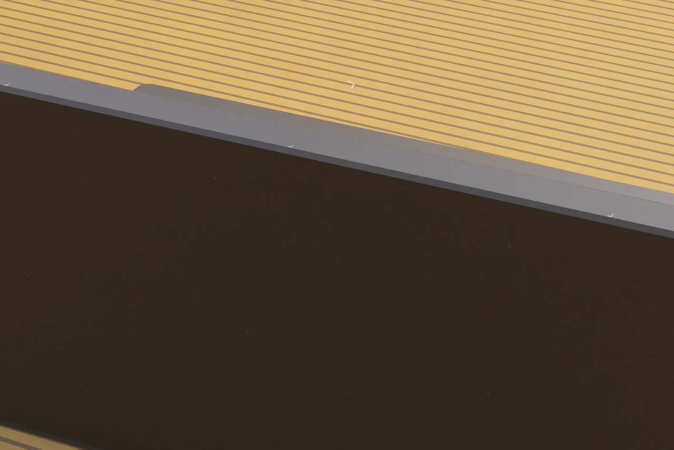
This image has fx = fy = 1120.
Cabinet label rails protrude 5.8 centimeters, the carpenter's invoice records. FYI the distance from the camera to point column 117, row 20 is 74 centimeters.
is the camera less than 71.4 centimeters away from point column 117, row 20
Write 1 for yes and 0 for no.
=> 0
